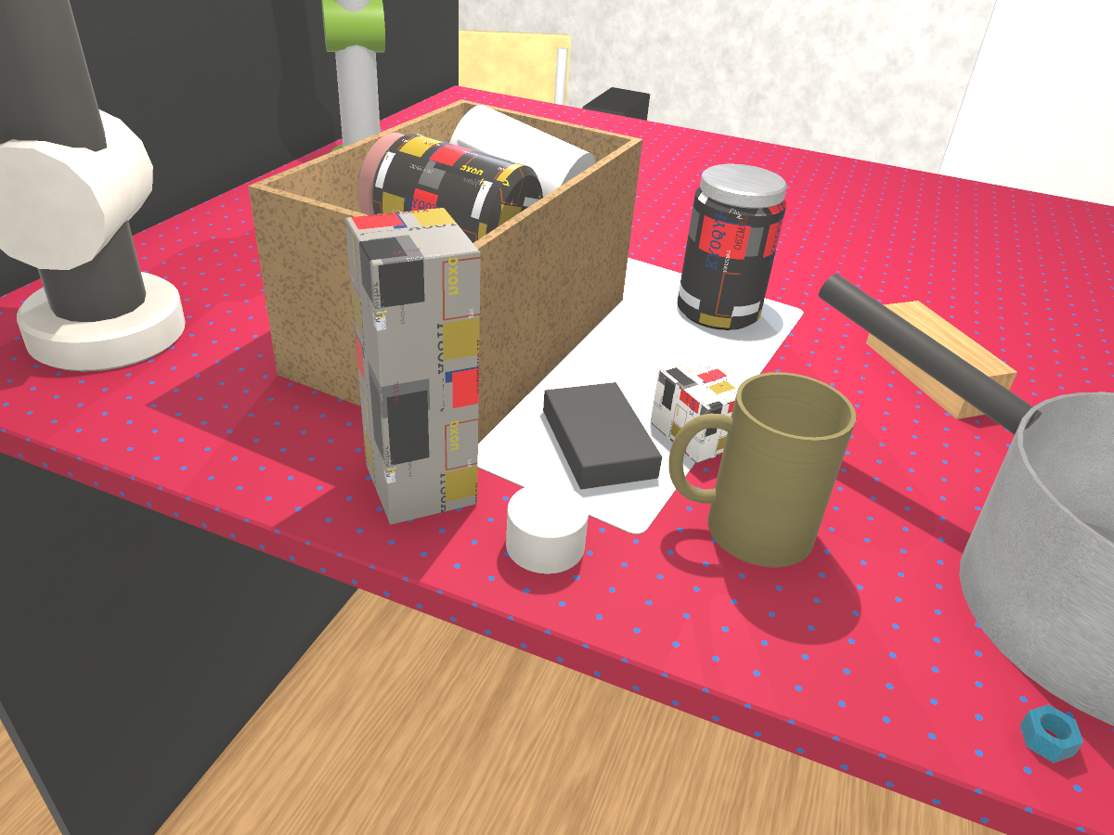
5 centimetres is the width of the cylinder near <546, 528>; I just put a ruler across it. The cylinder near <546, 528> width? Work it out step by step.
True span: about 5.0 cm (from the question)
There's nothing to calculate: the width is 5.0 cm.
